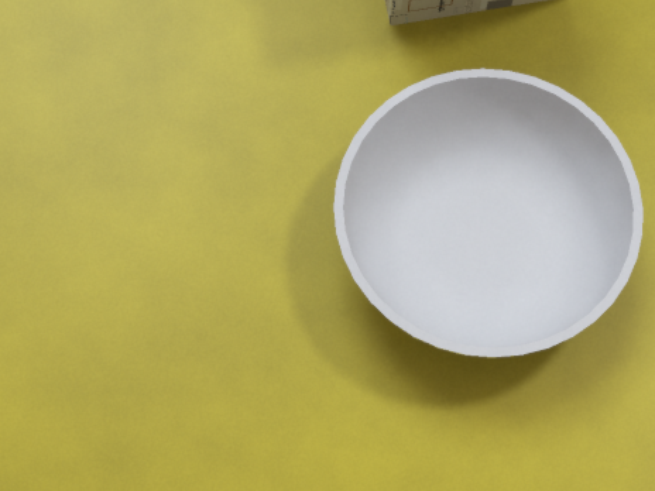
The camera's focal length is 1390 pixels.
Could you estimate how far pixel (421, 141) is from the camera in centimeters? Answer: 47.3
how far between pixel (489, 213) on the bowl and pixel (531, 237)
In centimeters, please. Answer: 1.6
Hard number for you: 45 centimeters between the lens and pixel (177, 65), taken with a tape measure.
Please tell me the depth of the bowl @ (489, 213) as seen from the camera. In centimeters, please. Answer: 42.9
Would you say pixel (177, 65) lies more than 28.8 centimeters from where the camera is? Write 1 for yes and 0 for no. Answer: 1
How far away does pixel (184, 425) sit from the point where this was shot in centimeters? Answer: 41
